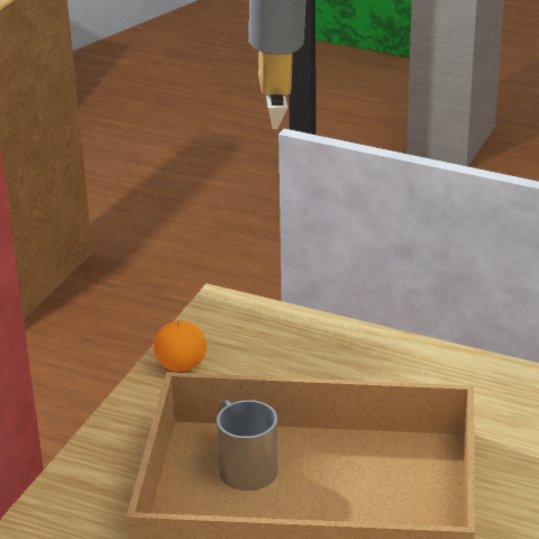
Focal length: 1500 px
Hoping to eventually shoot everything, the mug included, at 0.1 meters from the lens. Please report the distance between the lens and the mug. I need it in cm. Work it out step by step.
Actual size ≈ 6.8 cm
Edge pixels: (217, 445), (276, 444)
Apparent size = √((276 - 217)² + (445 - 444)²) = 59 px
Depth = focal length × actual size / apparent size = 1500 × 6.8 / 59 = 172.9 cm
